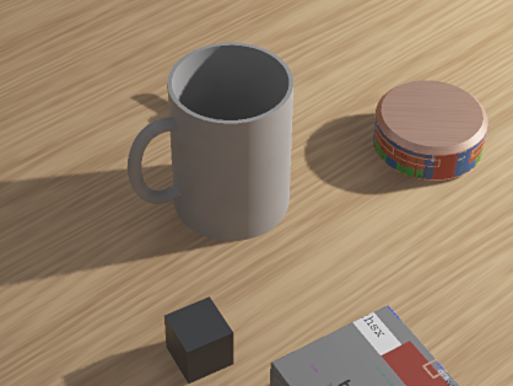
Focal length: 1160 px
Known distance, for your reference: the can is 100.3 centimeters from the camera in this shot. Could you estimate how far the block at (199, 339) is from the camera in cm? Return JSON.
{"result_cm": 84.4}
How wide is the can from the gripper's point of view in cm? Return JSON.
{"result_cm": 9.5}
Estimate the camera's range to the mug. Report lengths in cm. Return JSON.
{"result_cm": 90.5}
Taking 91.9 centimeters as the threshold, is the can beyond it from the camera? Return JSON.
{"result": true}
